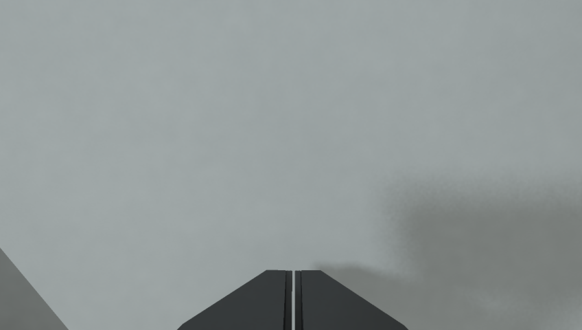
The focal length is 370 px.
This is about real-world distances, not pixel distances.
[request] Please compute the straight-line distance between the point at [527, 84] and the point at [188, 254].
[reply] 4.4 inches
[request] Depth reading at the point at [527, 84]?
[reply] Estimated at 3.8 inches.
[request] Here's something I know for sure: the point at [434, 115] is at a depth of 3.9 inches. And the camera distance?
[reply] Depth: 3.9 inches.
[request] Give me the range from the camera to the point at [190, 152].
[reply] It's 4.1 inches away.
